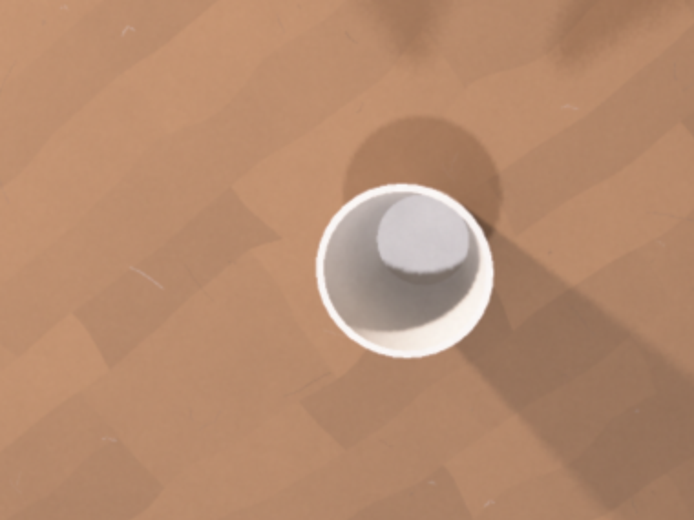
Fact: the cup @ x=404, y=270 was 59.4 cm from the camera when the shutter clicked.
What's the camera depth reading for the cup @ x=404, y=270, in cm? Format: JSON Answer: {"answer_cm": 59.4}
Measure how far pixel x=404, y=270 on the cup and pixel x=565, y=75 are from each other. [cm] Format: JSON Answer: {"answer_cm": 17.3}
